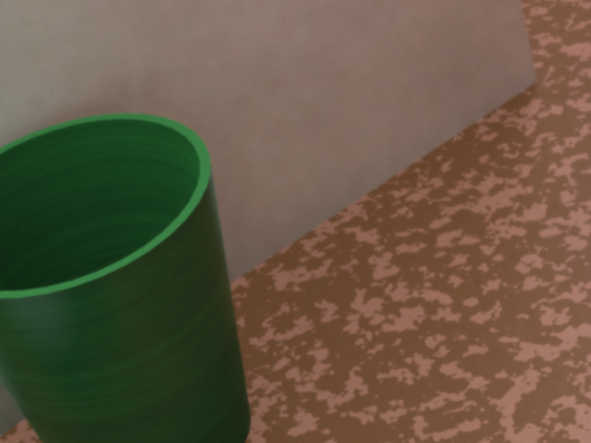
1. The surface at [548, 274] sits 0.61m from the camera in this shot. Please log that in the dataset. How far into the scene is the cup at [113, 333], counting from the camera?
0.515m
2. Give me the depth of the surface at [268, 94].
0.631m
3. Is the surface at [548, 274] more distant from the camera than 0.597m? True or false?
true
